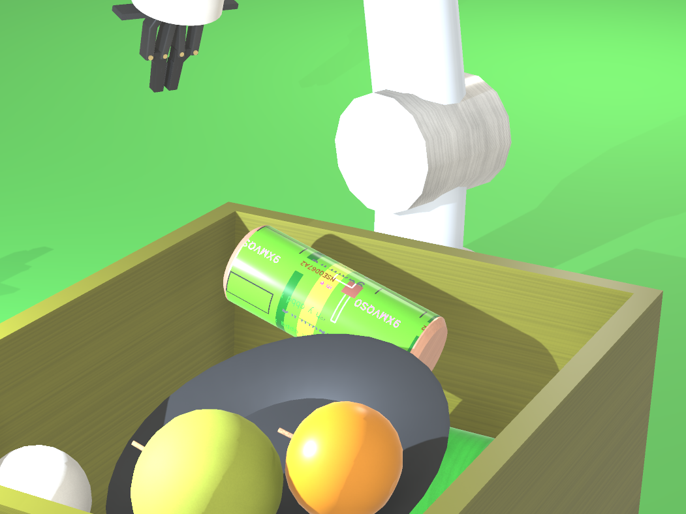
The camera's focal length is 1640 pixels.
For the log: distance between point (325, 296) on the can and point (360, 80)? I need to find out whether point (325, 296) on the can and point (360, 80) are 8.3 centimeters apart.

Approximately 112.6 centimeters

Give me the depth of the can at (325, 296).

Approximately 97.8 centimeters

